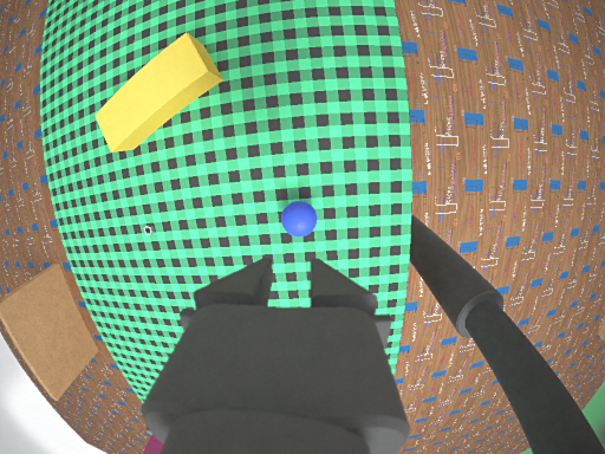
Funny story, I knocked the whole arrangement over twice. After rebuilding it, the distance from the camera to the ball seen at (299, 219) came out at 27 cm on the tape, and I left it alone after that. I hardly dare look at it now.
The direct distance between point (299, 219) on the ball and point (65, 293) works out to 197.6 cm.
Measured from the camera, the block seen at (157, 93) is 22.5 cm away.
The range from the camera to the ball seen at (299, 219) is 27 cm.
